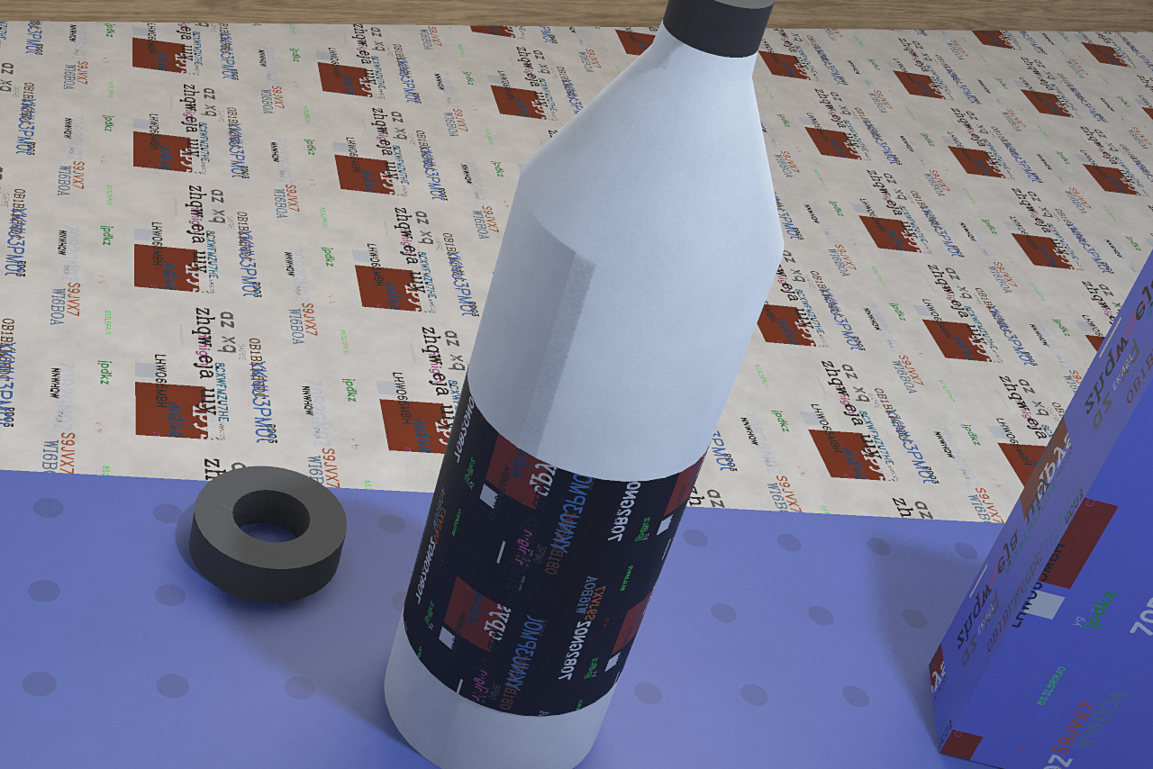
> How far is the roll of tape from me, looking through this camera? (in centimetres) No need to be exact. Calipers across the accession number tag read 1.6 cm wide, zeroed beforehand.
~67 cm
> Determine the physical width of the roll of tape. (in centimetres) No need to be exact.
~6 cm
